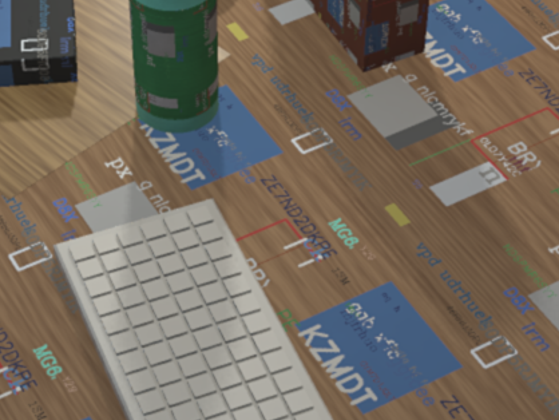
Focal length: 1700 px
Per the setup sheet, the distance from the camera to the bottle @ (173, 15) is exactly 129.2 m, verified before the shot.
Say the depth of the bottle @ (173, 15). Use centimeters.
It looks closer to 129.2 cm, so I'd double-check that 129.2 m.
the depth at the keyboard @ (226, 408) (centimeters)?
117.7 cm
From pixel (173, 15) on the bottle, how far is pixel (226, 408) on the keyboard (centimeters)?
31.1 cm
